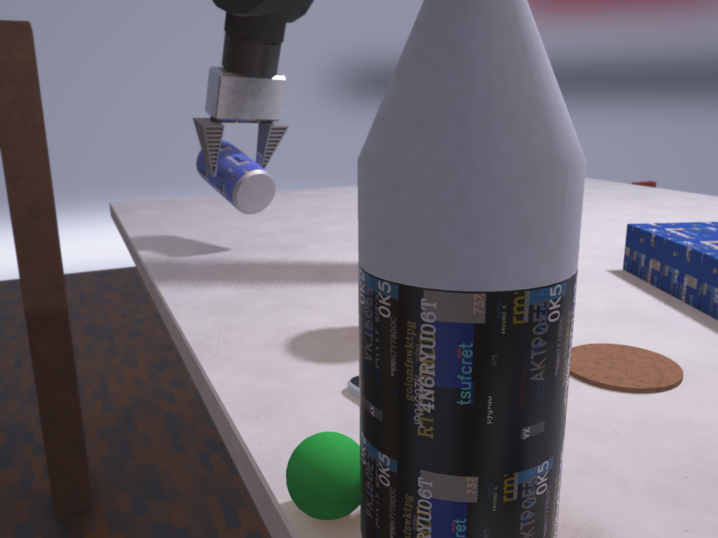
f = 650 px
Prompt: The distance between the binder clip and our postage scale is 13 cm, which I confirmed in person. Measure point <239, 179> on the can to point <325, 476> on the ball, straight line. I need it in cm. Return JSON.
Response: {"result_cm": 60.2}

